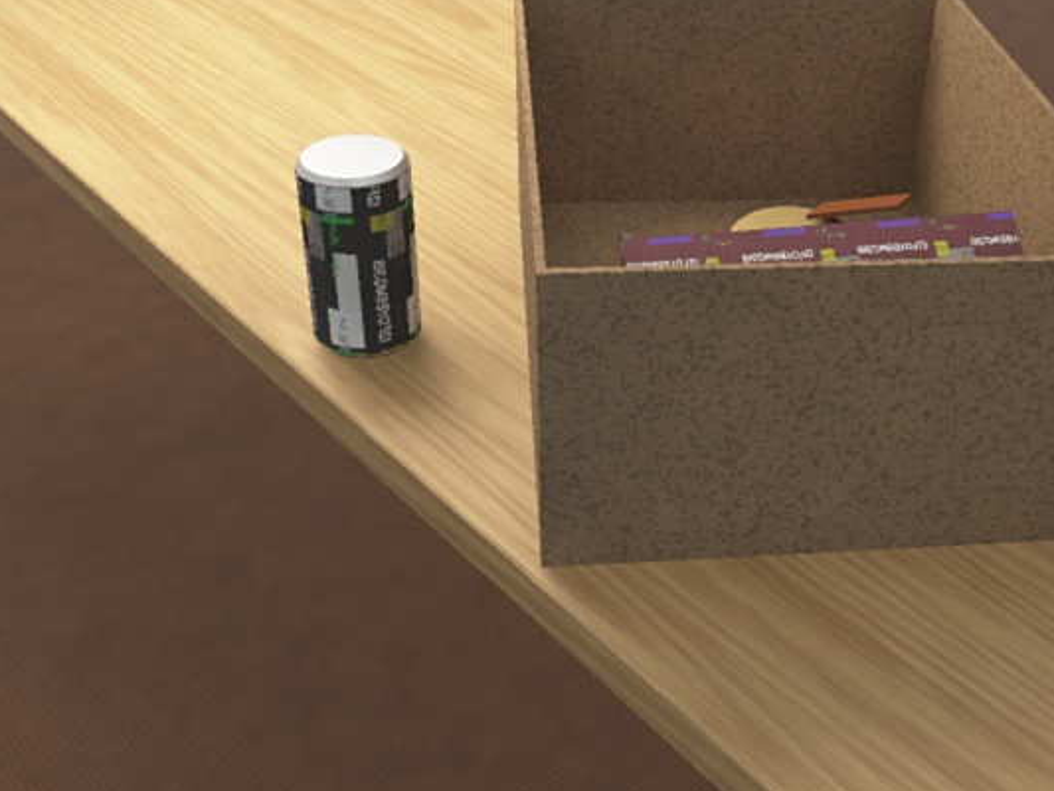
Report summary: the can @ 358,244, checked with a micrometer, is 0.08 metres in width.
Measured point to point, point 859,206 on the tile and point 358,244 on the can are 0.42 metres apart.
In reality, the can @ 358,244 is 0.08 metres wide.
